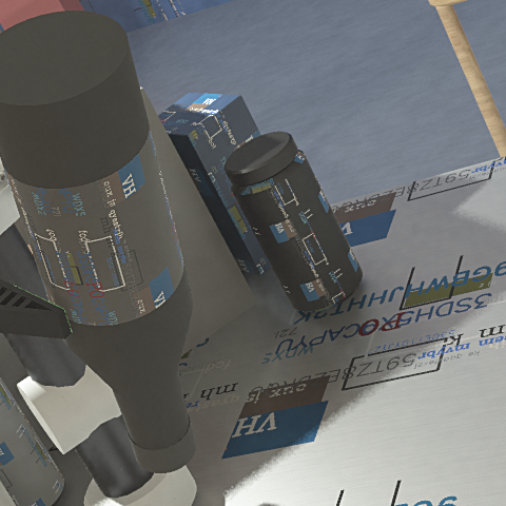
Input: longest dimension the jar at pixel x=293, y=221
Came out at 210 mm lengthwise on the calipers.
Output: 210 mm
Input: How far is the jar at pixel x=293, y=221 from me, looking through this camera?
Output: 1676 mm
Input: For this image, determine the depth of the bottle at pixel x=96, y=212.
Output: 812 mm
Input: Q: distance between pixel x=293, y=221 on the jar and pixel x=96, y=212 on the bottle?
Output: 881 mm
